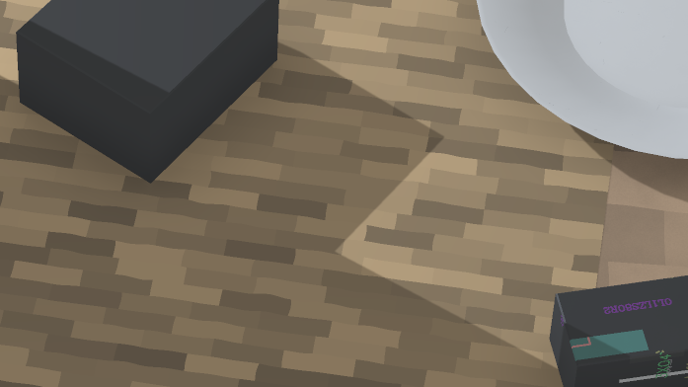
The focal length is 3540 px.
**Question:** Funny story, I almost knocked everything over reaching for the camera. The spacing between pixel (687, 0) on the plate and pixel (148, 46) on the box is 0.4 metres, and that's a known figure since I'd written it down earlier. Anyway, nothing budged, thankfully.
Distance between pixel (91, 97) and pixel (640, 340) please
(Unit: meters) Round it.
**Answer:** 0.4 metres

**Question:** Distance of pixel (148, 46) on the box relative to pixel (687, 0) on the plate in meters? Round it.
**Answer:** 0.4 metres

